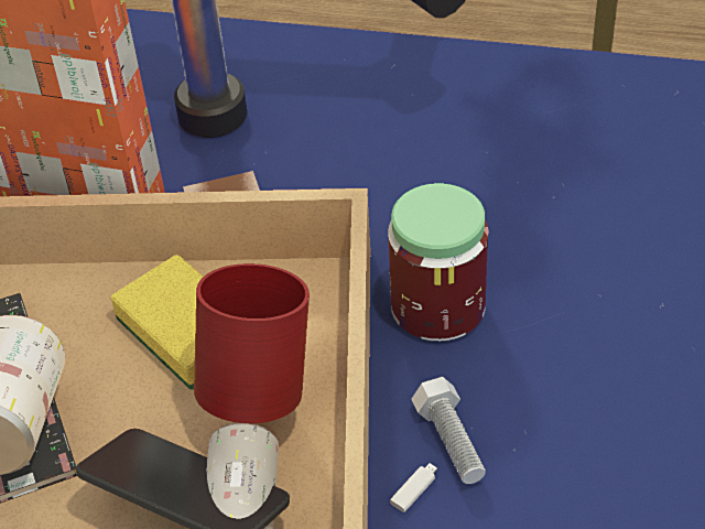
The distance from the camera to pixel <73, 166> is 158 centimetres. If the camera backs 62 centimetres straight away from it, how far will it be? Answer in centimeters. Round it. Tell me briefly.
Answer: That would be 220 centimetres.
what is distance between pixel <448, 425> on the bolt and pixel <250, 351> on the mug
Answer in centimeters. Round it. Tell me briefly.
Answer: I get 24 centimetres.
